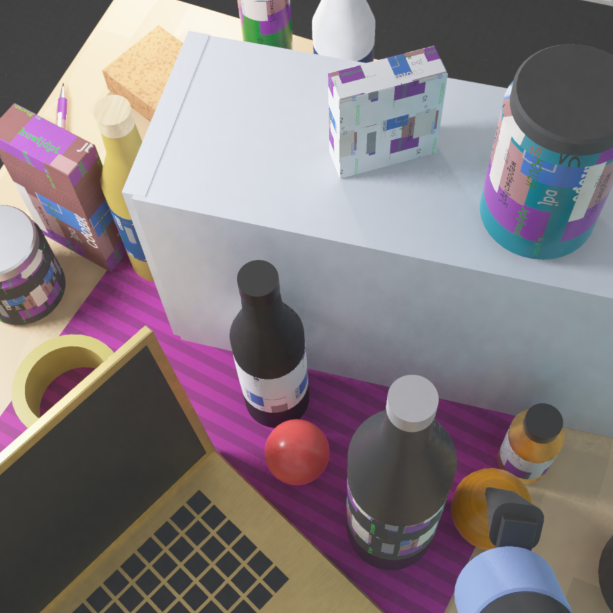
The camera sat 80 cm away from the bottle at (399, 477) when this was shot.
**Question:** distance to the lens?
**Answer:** 80 cm

